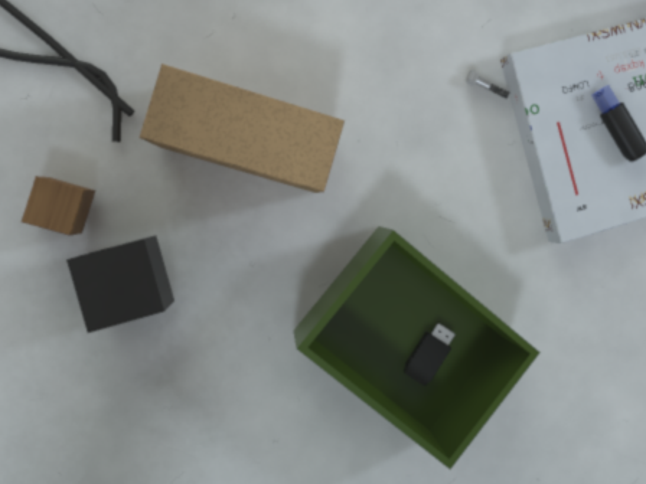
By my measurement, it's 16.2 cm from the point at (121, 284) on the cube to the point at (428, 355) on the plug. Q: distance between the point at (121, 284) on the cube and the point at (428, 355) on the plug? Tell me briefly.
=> The answer is 16.2 cm.
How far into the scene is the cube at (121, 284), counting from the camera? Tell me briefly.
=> That's 33.7 cm.
